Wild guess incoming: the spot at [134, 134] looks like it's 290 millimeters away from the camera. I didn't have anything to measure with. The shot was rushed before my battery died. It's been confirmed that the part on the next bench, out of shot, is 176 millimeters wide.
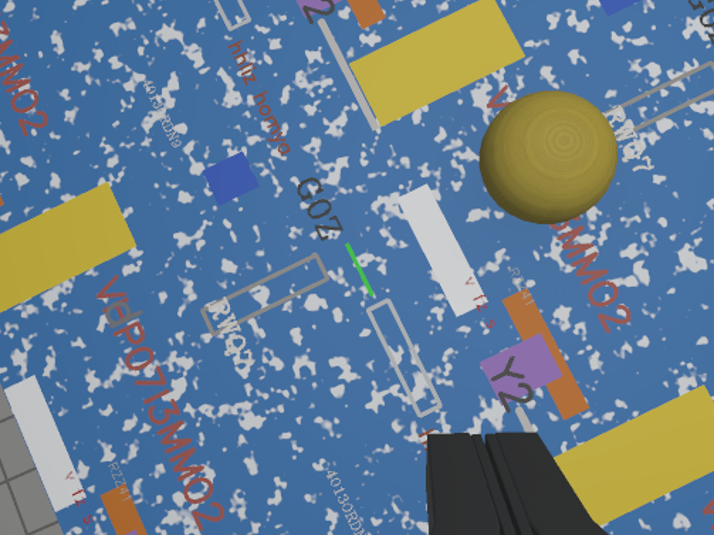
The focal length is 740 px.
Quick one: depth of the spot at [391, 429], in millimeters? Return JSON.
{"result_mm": 255}
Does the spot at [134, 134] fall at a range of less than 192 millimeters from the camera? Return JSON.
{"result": false}
